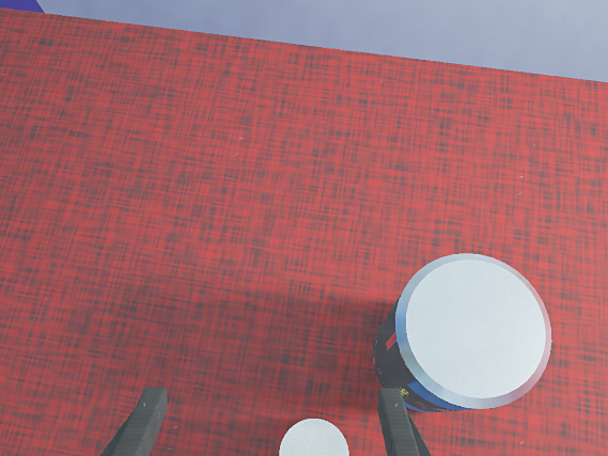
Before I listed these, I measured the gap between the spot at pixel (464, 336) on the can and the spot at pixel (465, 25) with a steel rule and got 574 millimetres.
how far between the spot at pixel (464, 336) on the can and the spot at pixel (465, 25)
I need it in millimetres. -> 574
